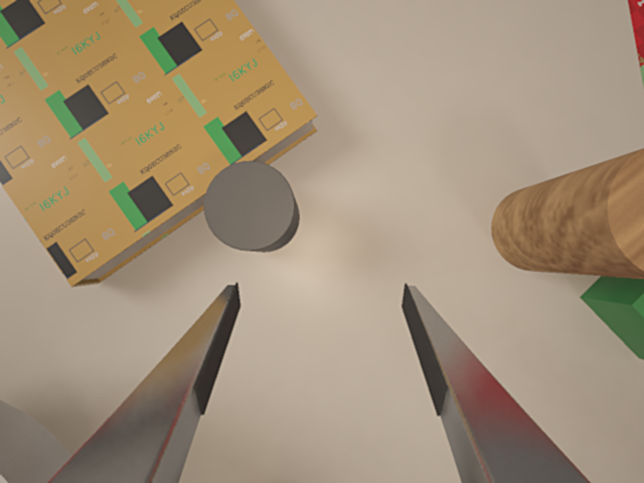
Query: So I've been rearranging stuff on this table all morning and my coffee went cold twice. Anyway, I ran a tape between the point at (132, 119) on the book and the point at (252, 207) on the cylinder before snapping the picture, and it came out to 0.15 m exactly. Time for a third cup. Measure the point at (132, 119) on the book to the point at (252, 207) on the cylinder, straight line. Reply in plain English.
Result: A straight line from the point at (132, 119) on the book to the point at (252, 207) on the cylinder would be 0.15 m long.
